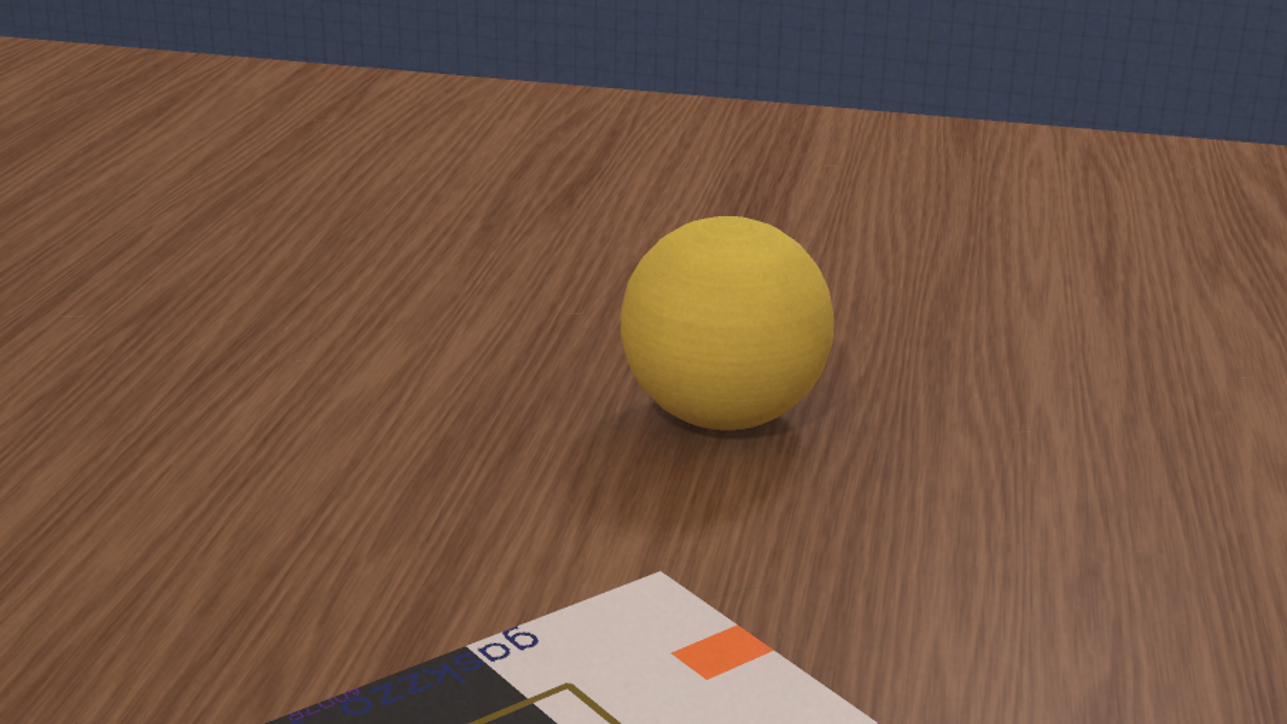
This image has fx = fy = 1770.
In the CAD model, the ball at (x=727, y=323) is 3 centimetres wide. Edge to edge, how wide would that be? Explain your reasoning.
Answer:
Physical span = 3.0 cm (given)
So the width is 3.0 cm.
